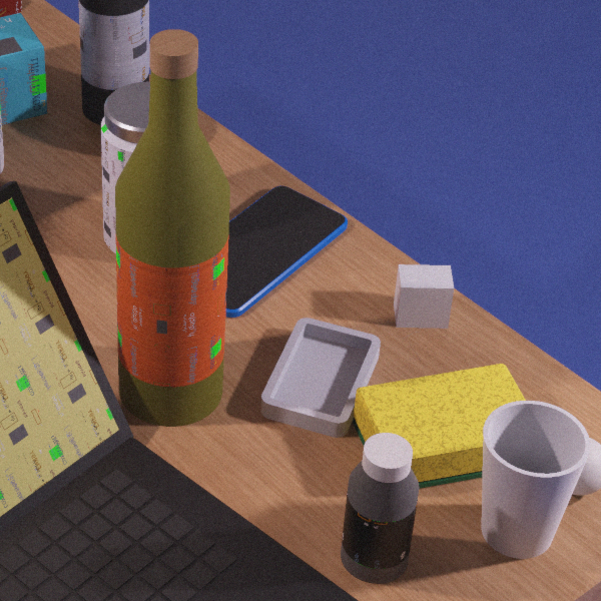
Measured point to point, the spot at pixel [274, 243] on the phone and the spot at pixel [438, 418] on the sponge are 23.9 cm apart.
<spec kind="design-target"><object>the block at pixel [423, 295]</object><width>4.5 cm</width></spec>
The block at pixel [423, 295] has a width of 4.2 cm.
